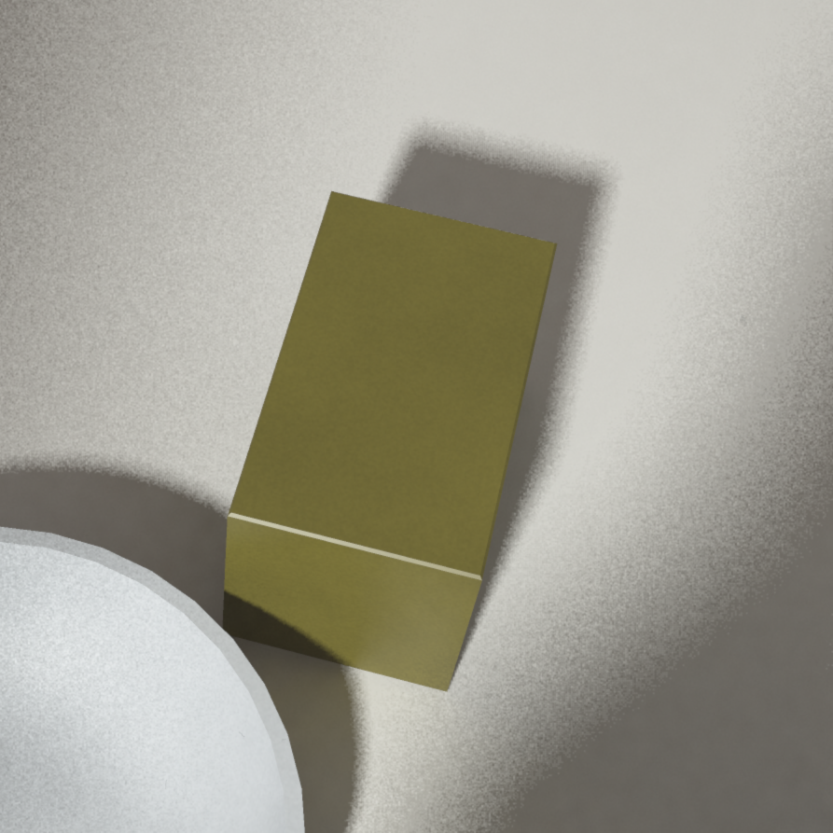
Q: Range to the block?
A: About 30cm.
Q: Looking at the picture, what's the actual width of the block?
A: About 4.3cm.
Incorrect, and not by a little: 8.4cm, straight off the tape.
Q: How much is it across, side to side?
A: 8.4cm.
